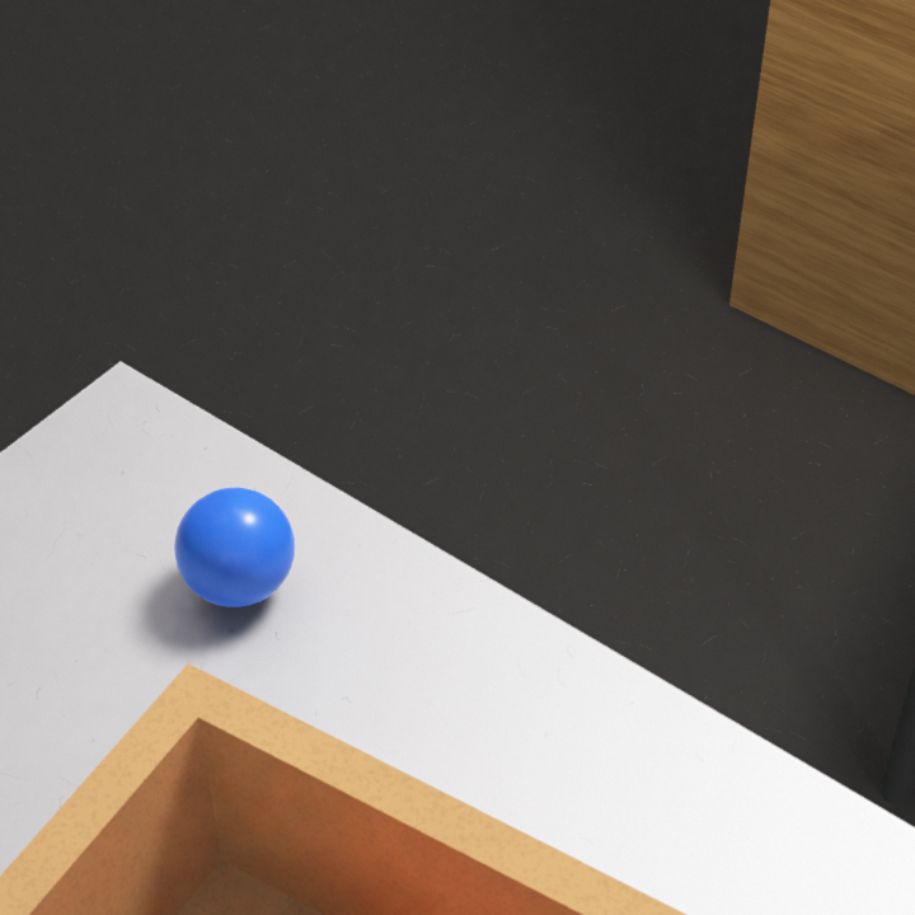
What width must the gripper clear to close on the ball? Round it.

4 centimetres

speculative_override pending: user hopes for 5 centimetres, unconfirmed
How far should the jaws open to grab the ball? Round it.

4 centimetres

